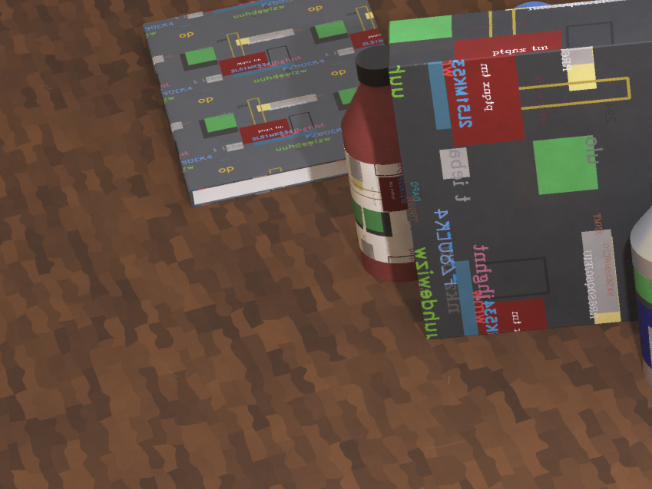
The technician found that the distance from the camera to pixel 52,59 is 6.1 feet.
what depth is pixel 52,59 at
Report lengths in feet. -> 6.1 feet
